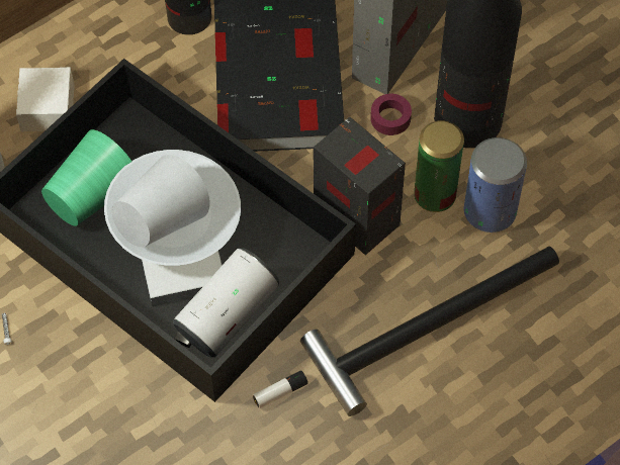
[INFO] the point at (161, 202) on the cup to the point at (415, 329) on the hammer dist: 1.1 ft
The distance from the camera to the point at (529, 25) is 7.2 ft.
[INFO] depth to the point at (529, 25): 7.2 ft
